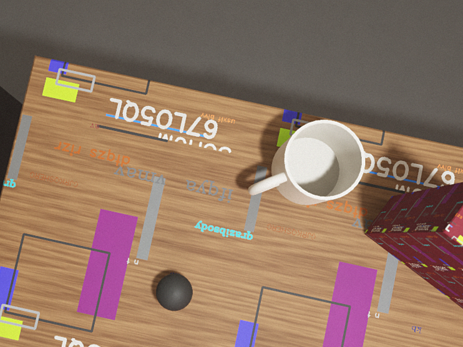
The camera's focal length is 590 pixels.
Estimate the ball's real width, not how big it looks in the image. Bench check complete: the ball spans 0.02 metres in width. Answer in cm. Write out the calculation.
True span = 2.0 cm, as given
No estimate is needed, so the answer is 2.0 cm.
